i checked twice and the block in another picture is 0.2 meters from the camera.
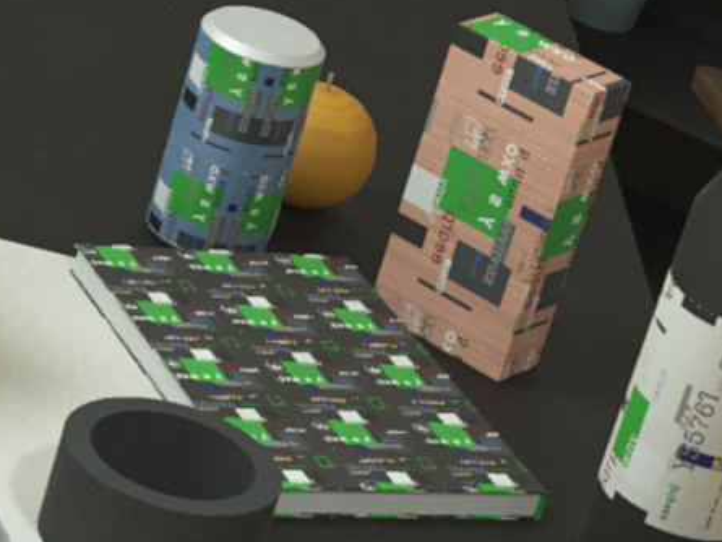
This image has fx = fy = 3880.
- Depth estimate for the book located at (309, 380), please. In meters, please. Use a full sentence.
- The z-distance from the camera to the book located at (309, 380) is 1.89 meters.
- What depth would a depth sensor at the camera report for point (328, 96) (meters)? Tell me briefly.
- The camera is separated from point (328, 96) by 2.09 meters.
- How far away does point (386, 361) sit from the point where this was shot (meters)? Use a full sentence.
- Relative to the camera, point (386, 361) sits at a depth of 1.94 meters.
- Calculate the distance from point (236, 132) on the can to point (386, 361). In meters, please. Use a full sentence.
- The distance from point (236, 132) on the can to point (386, 361) is 0.15 meters.
